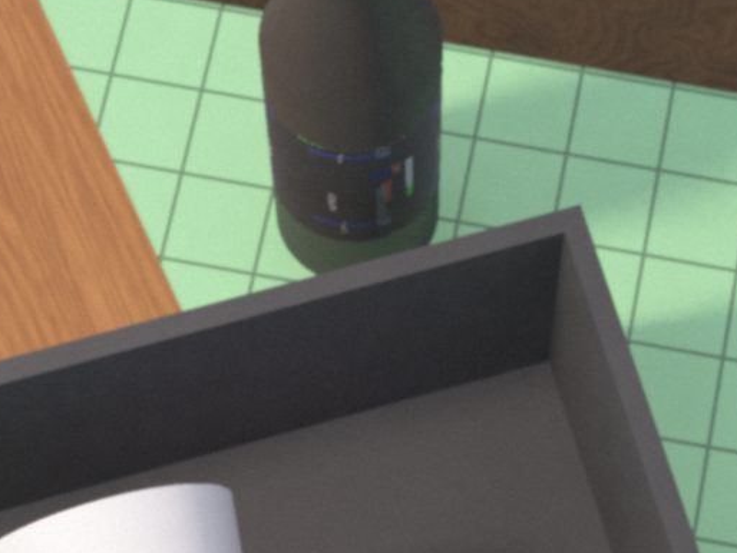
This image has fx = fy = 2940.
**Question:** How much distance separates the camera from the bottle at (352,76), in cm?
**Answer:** 92.6 cm

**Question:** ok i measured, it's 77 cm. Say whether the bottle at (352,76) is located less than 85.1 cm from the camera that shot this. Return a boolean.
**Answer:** true

